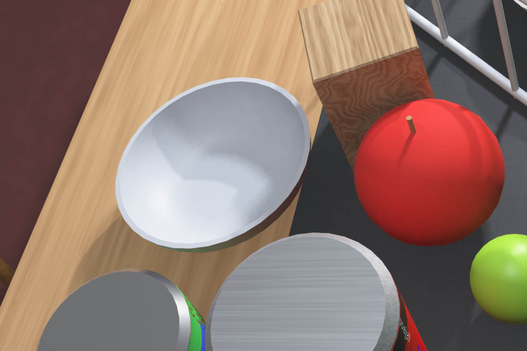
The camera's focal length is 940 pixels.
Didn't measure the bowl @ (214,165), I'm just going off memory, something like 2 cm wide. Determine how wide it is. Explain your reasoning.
Distance: about 49.8 cm
Edge pixels: (134, 230), (297, 101)
Apparent size = sqrt((297 - 134)^2 + (230 - 101)^2) = 208 px
Actual size = distance * apparent size / focal length = 49.8 * 208 / 940 = 11.0 cm
